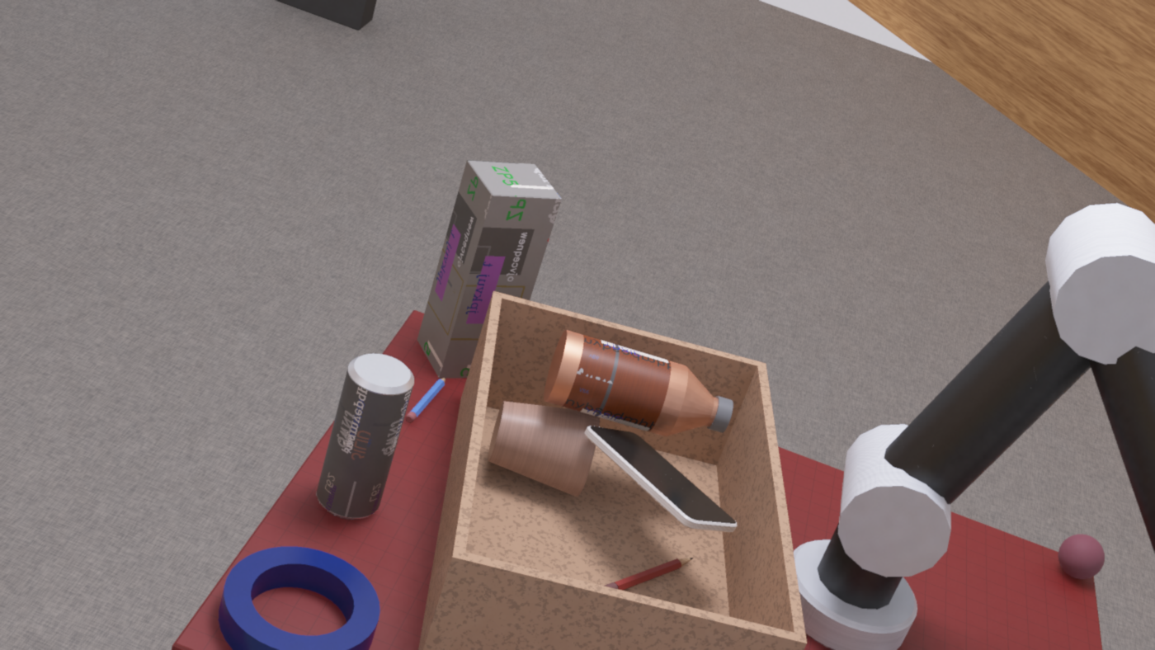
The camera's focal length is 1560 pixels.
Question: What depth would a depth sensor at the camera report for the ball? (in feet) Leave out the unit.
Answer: 4.8

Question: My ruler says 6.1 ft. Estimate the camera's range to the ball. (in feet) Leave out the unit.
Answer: 6.1

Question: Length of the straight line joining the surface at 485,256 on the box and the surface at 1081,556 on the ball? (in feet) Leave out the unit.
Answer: 2.6

